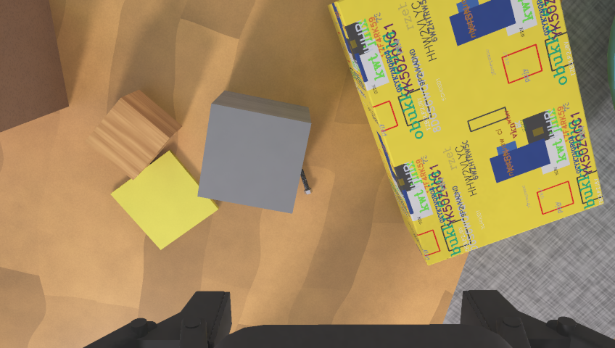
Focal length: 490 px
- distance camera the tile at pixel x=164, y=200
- 309 mm
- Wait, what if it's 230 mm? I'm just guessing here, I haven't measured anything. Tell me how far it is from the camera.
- 309 mm
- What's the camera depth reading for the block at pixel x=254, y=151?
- 254 mm
